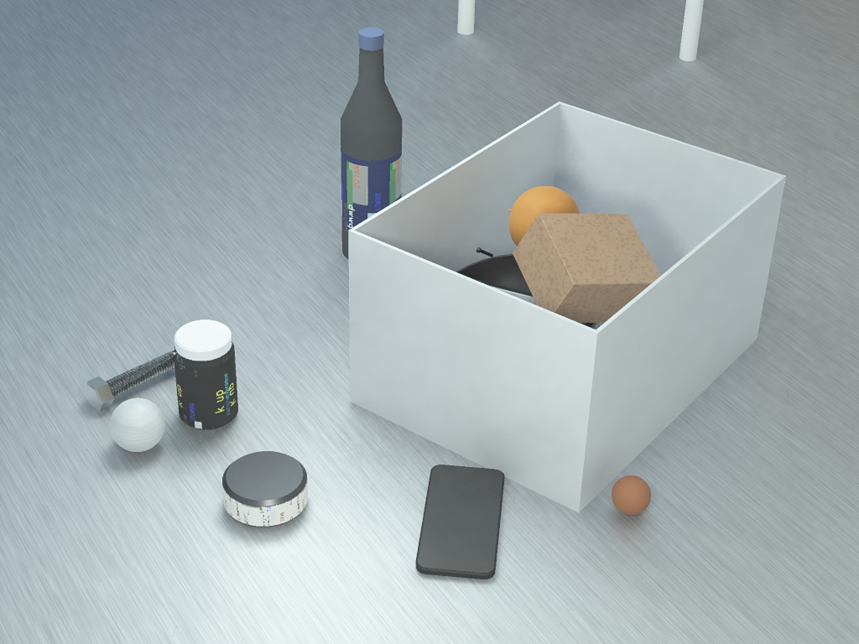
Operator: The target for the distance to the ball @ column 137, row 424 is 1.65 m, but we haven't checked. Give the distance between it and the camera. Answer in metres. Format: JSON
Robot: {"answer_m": 1.51}
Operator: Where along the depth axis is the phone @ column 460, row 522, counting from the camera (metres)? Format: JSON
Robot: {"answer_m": 1.45}
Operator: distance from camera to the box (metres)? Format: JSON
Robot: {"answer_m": 1.48}
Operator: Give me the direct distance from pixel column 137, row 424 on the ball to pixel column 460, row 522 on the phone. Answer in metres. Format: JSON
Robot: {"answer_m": 0.35}
